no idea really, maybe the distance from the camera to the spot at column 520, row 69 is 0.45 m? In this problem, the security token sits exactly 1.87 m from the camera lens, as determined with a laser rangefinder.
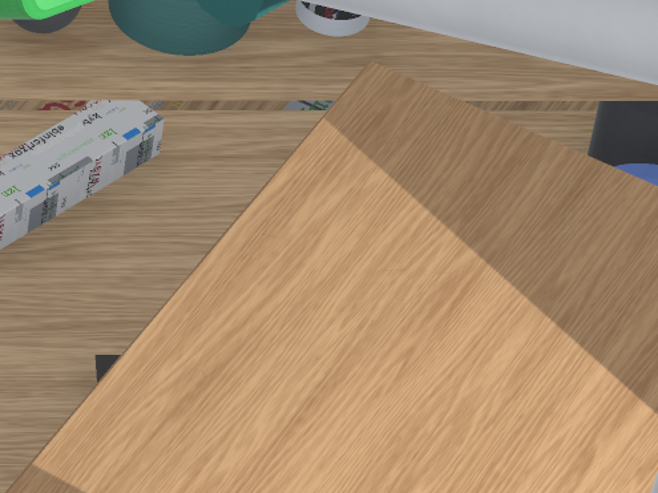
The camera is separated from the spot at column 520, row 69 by 3.58 m.
